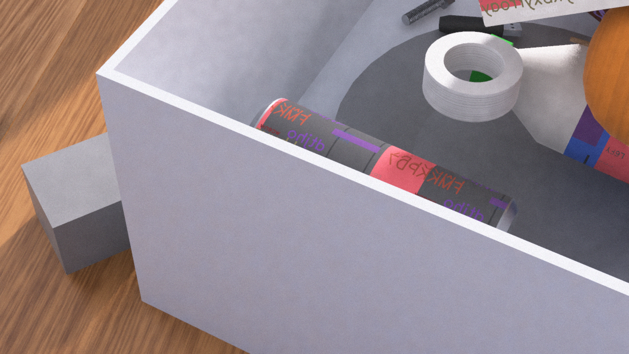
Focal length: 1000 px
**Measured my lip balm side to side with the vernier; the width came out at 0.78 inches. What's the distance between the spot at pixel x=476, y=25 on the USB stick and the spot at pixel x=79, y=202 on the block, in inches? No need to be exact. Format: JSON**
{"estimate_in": 11}

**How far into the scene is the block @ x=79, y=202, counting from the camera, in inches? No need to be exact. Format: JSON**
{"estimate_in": 20}

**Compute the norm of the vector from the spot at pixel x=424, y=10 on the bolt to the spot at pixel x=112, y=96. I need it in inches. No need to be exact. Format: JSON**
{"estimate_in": 12}

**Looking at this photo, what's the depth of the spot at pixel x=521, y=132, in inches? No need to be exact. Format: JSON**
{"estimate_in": 24}

